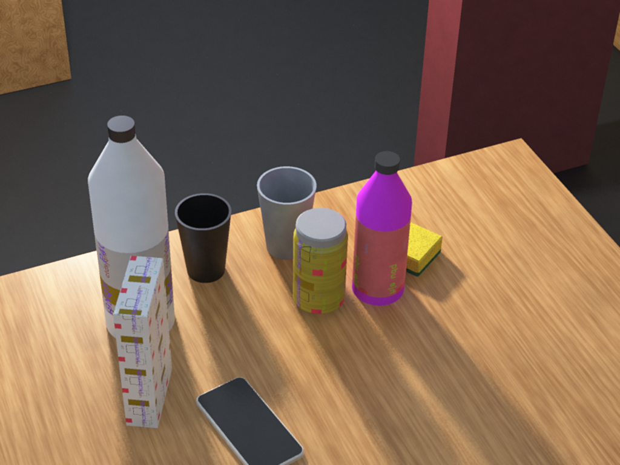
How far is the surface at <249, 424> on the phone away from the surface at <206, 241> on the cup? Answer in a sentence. A straight line from the surface at <249, 424> on the phone to the surface at <206, 241> on the cup would be 0.26 m long.
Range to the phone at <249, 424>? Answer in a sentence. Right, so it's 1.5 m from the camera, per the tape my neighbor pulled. The phone at <249, 424> sits 1.5 m from the camera.
